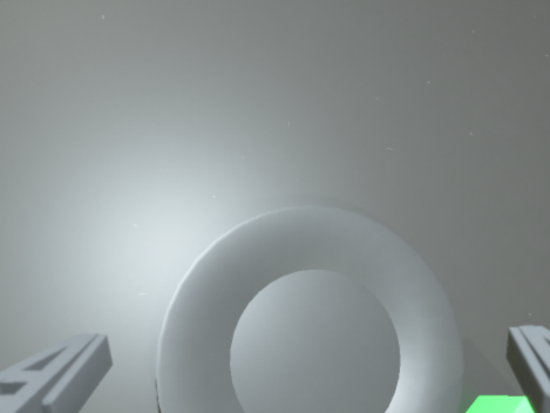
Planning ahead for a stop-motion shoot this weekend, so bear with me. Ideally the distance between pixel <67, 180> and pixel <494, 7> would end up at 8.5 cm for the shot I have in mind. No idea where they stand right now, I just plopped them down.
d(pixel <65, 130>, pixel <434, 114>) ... 31.9 cm.
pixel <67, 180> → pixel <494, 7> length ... 46.3 cm.
